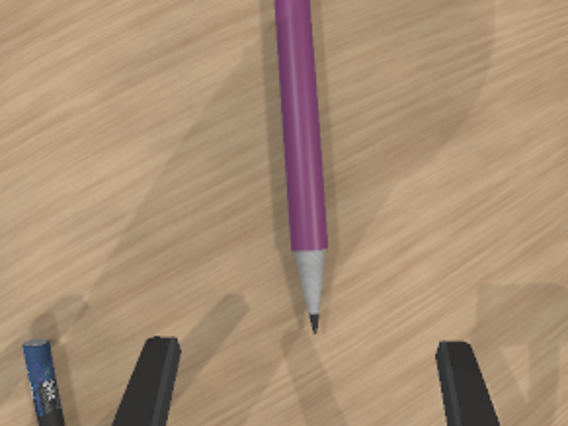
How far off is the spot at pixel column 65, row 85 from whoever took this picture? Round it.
Approx. 0.16 m
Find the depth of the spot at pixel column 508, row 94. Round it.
Approx. 0.2 m
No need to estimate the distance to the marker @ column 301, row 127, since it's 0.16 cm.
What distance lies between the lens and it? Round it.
About 0.16 m, going by the photo. Is 0.16 cm a typo?
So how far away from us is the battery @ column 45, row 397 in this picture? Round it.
Approx. 0.15 m
